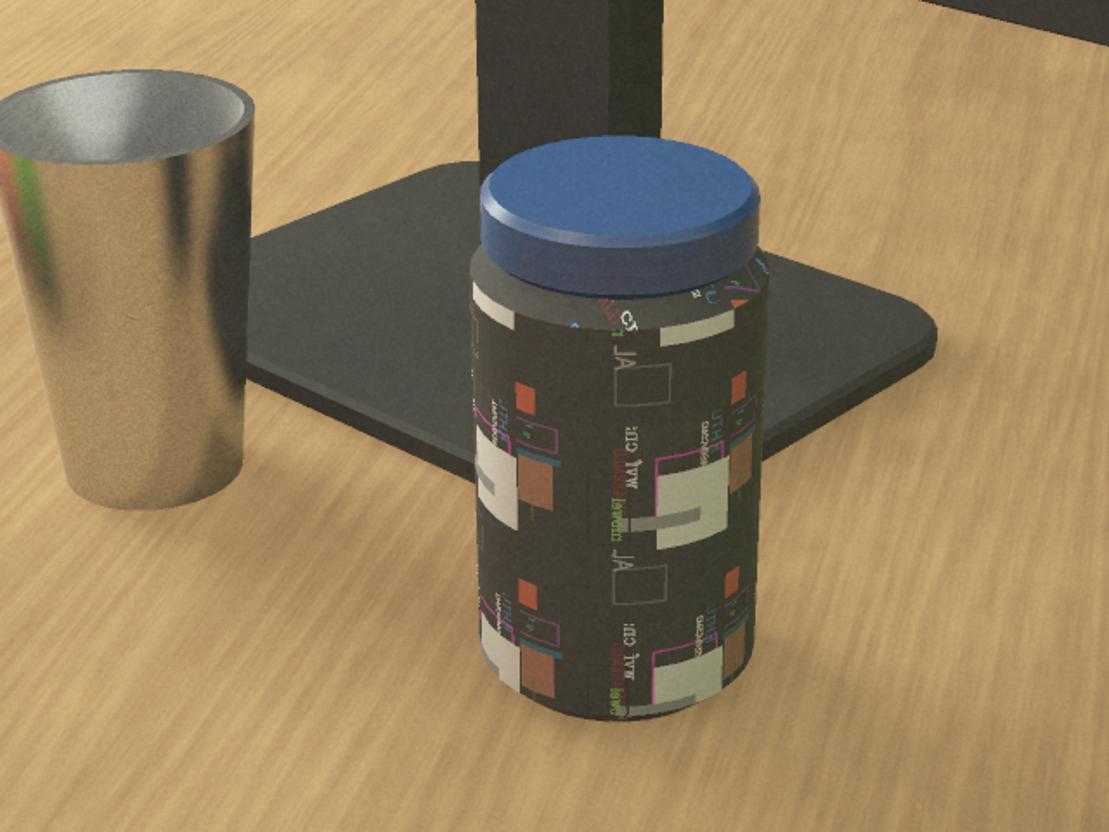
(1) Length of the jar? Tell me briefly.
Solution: I'd say 0.137 metres.
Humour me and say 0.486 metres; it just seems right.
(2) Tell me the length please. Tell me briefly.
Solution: About 0.137 metres, I think.
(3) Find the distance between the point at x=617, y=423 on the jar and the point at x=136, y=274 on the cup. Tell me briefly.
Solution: The distance is about 0.159 metres.
